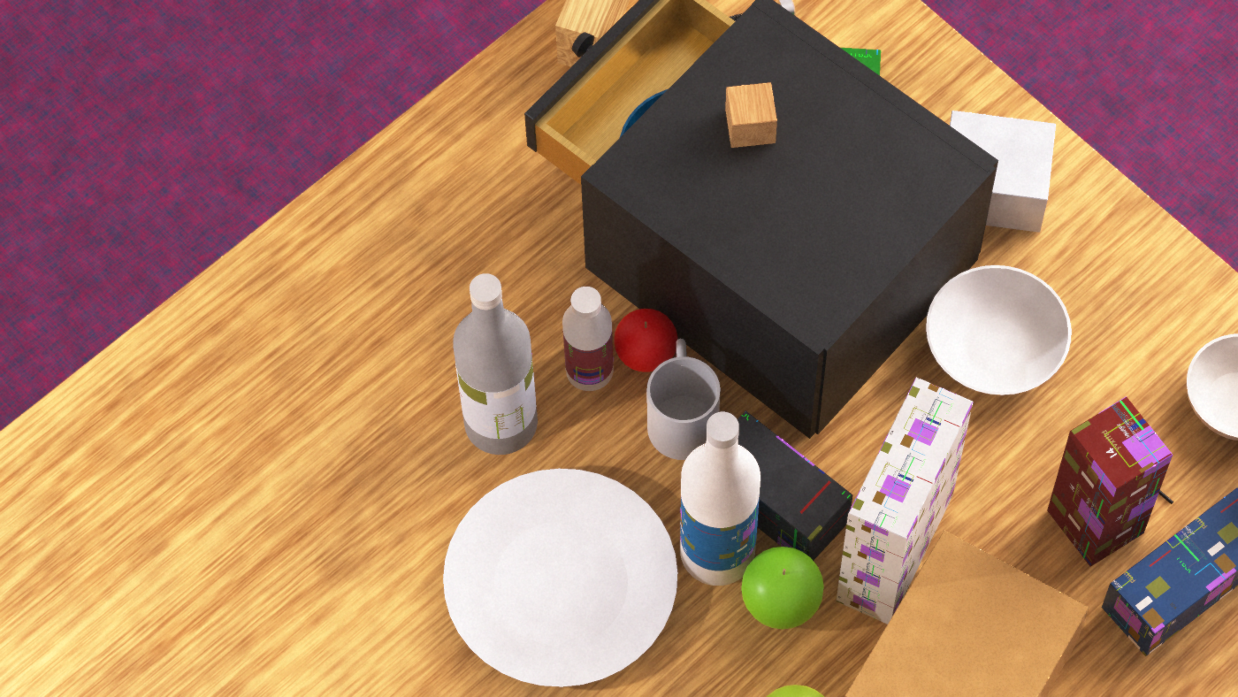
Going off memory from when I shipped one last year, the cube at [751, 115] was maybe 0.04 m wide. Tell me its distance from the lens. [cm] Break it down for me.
Physical size ≈ 4.8 cm
Endpoints: (727, 117), (774, 112)
Apparent size = sqrt((774 - 727)^2 + (117 - 112)^2) = 47 px
Focal length ≈ 3020 px
Distance from the camera = focal length * physical size / apparent size = 3020 * 4.8 / 47 = 308.4 cm
